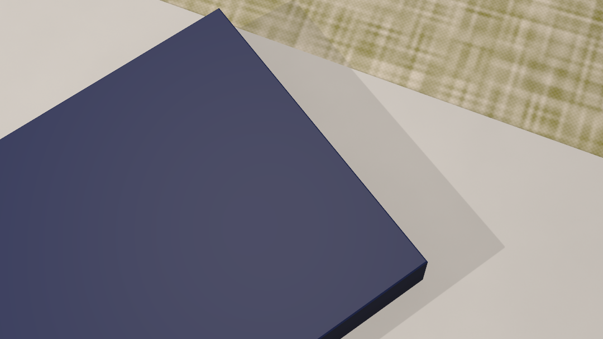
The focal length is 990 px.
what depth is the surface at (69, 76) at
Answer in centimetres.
Roughly 61.7 centimetres.
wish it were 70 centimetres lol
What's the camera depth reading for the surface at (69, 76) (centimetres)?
61.7 centimetres from the camera.
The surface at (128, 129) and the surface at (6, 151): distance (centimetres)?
About 7 centimetres apart.
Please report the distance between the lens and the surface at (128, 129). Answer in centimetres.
Roughly 56.5 centimetres from the viewpoint.
